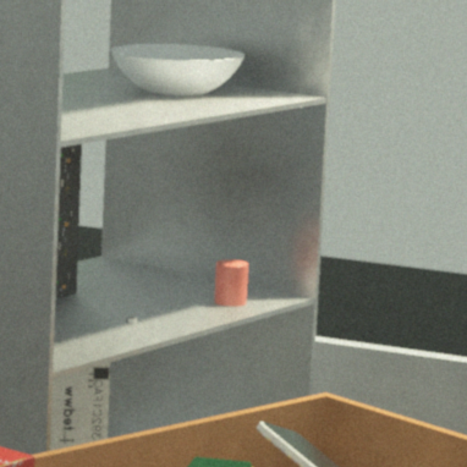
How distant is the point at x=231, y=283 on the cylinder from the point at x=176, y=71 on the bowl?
0.22 m
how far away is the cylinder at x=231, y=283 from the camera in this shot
2.36 m
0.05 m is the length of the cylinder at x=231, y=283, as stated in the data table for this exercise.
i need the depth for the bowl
2.5 m
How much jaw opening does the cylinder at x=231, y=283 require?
0.03 m
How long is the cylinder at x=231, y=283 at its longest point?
0.05 m
